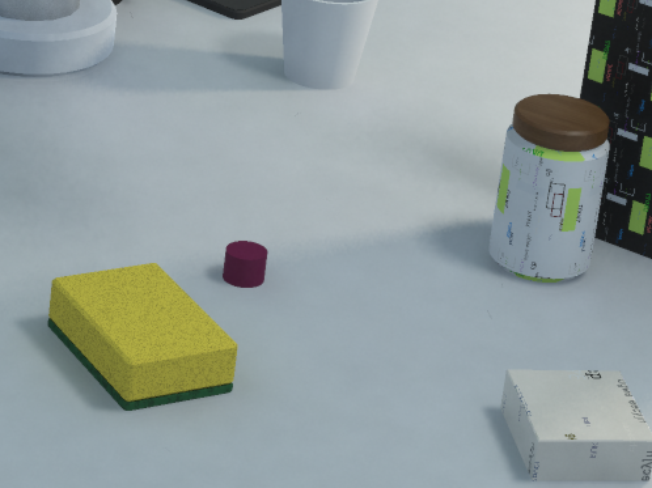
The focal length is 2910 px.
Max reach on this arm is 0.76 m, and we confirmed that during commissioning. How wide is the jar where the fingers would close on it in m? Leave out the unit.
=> 0.07
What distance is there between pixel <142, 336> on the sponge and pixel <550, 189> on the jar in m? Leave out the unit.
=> 0.32
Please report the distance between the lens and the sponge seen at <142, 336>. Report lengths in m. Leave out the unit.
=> 1.77
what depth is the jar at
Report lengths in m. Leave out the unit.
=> 1.96
